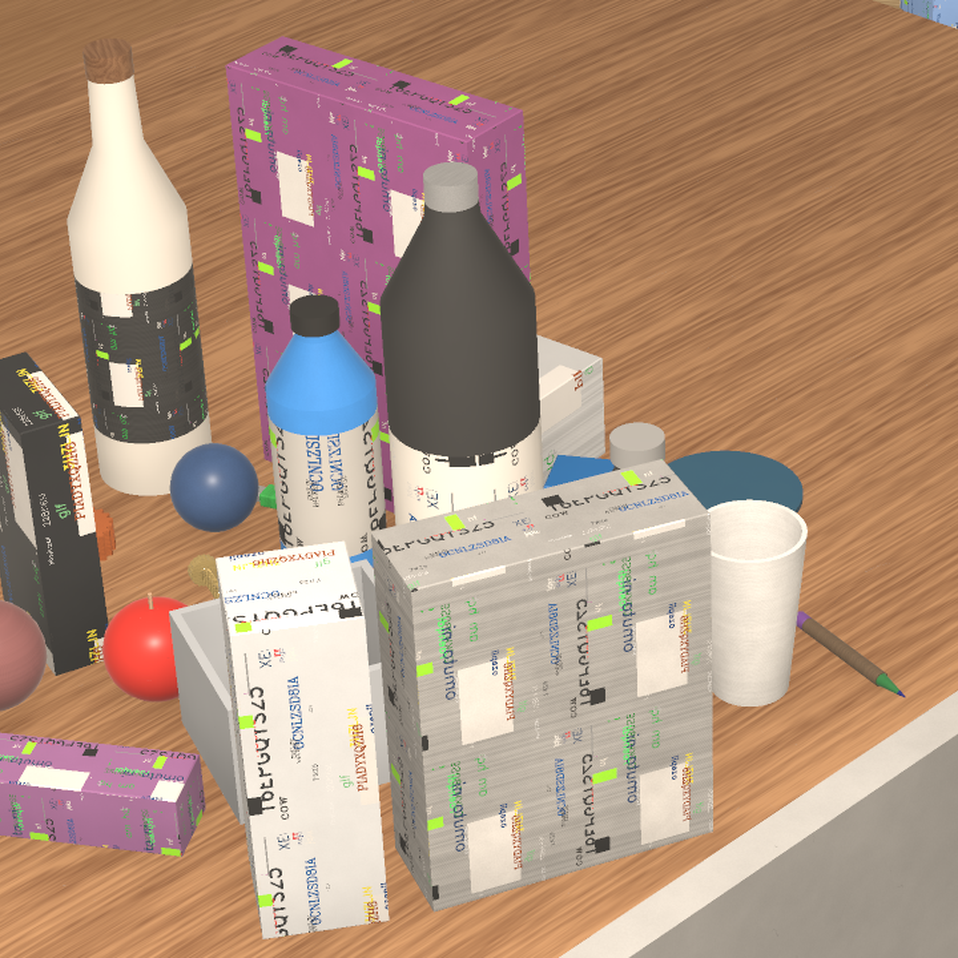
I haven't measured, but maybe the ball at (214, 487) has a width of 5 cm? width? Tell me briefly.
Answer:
Just about 6 cm.
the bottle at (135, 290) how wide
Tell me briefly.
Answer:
Close to 7 cm.
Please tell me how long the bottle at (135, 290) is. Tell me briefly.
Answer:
Roughly 31 cm at its longest.
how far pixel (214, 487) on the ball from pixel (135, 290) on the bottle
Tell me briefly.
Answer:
It's about 13 cm.
